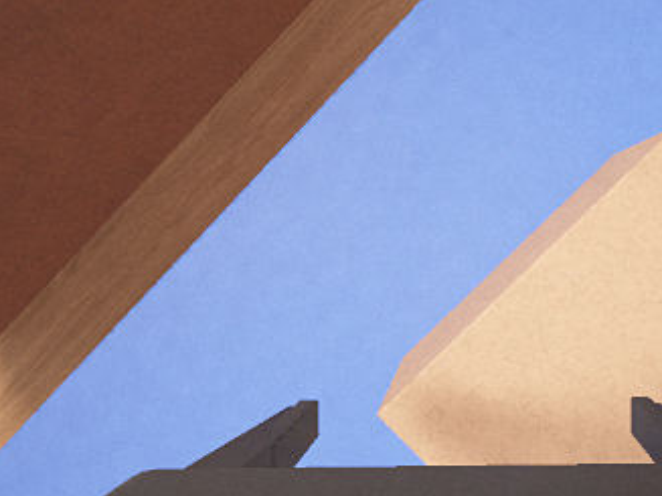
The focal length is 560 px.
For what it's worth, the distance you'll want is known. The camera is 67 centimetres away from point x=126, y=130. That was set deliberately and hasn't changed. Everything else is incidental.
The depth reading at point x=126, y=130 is 67 centimetres.
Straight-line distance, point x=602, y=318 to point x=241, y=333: 13 centimetres.
